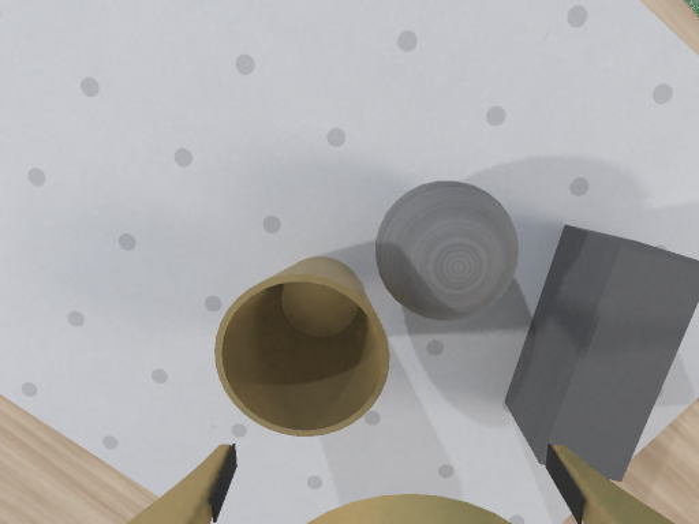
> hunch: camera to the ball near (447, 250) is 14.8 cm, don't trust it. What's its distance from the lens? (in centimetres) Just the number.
18.4
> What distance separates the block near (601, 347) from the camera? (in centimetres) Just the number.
19.9
